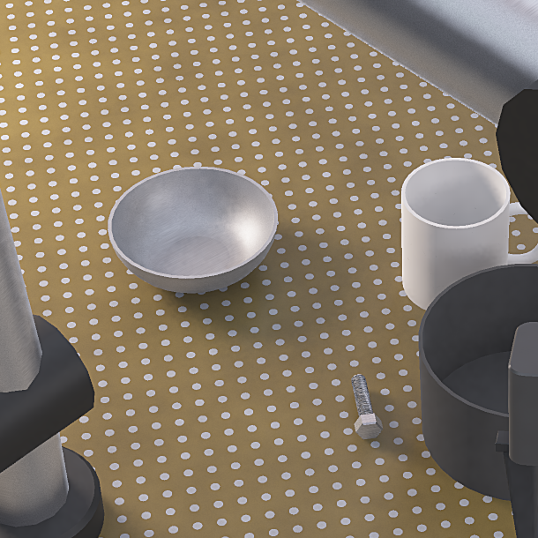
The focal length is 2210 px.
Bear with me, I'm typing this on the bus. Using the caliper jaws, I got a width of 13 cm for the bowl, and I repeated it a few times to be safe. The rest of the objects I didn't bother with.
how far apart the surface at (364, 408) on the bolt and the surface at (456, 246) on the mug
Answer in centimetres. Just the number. 14
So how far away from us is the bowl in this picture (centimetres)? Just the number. 176
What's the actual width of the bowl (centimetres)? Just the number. 13
